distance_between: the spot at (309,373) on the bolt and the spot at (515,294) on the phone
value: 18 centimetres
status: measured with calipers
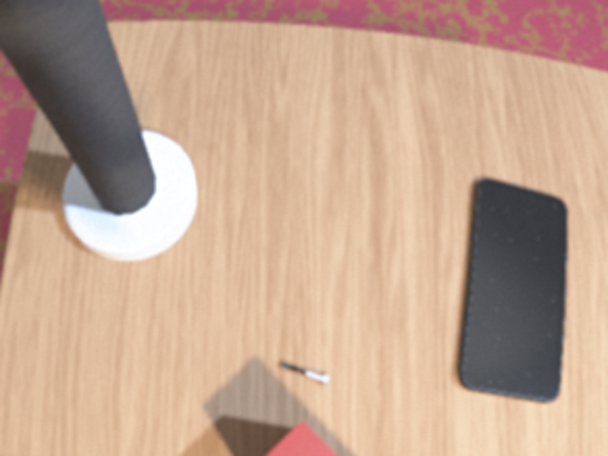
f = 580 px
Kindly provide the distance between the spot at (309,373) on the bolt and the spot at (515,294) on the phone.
18 centimetres
